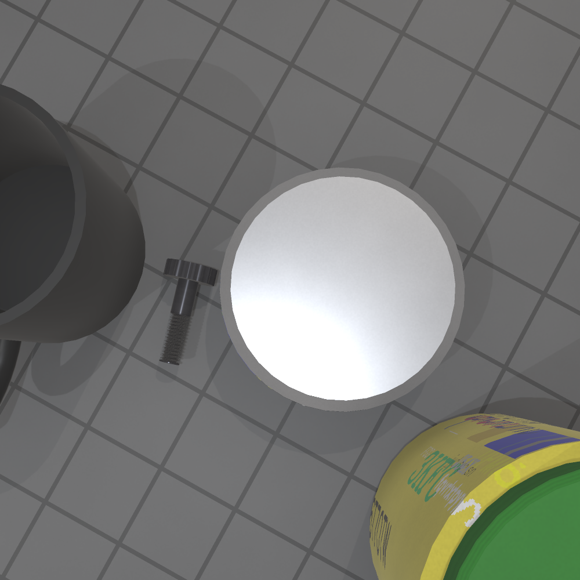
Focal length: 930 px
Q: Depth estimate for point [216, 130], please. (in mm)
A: Approx. 359 mm
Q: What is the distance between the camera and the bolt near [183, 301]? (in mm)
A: Approx. 340 mm
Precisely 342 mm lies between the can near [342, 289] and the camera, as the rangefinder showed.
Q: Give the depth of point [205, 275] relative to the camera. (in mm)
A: Approx. 363 mm
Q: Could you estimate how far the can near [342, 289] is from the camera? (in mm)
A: 342 mm
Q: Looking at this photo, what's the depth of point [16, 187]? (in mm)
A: Approx. 379 mm
